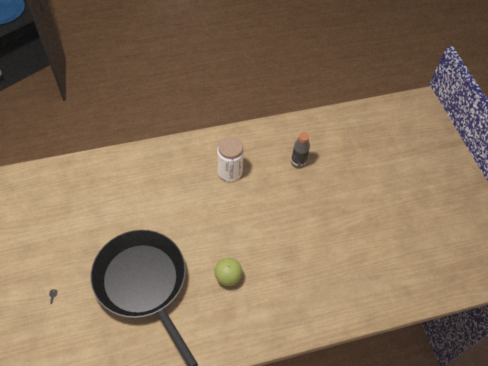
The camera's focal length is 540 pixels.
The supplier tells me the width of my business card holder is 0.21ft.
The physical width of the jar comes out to 0.2ft.
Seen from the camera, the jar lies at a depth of 4.9ft.
